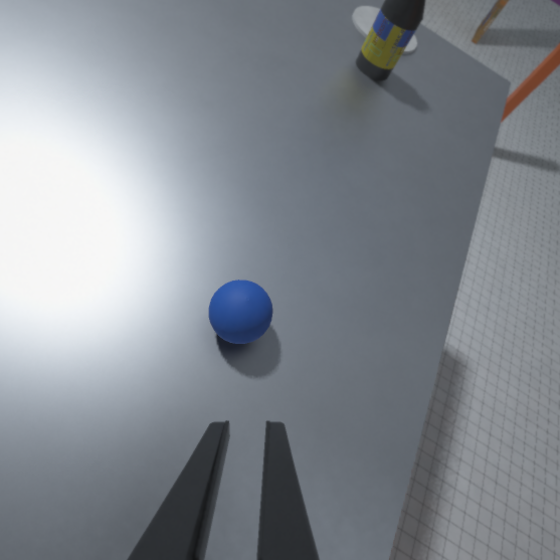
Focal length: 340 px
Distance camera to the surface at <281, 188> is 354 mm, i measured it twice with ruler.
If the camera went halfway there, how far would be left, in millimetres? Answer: 177 mm
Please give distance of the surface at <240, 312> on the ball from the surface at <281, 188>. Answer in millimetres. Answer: 172 mm
